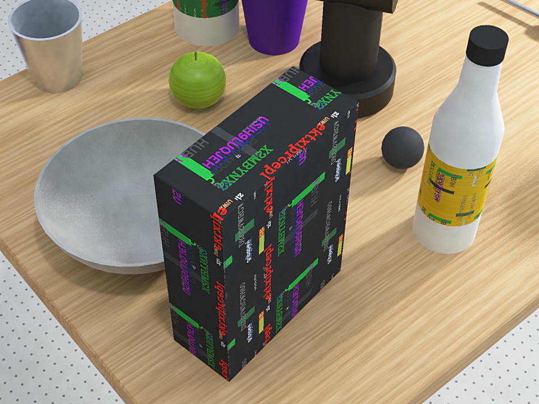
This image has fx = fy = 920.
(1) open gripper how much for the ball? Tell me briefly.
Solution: Just about 4.2 cm.
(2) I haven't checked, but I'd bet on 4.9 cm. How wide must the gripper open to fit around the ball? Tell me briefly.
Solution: 4.2 cm wide.
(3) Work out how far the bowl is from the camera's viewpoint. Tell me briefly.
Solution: 90 cm or so.
